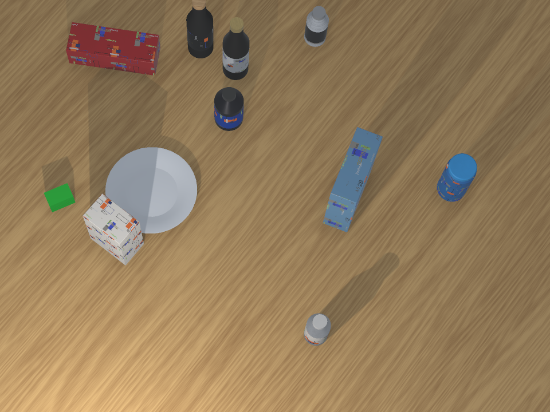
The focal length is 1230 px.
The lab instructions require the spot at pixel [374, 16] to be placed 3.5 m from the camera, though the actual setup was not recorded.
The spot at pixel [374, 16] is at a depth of 2.92 m.
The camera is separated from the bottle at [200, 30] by 2.74 m.
